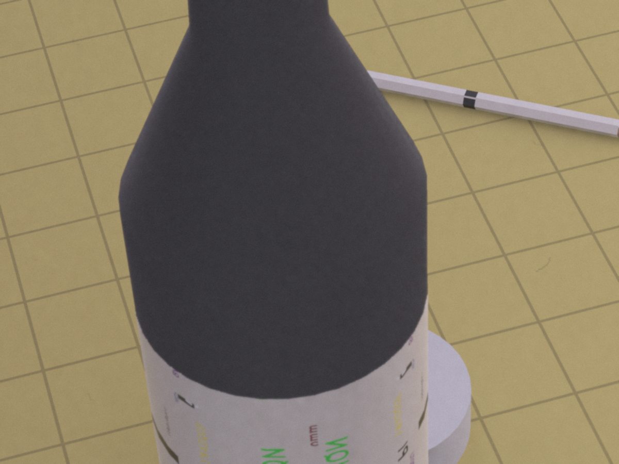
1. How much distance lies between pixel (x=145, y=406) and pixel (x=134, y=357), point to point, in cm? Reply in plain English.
Around 2.3 centimetres.
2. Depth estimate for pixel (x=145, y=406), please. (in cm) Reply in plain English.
Pixel (x=145, y=406) sits about 68.1 centimetres away.
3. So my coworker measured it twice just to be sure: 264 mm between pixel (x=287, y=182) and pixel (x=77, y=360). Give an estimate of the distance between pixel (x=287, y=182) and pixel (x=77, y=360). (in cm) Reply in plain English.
I get 26.4 centimetres.
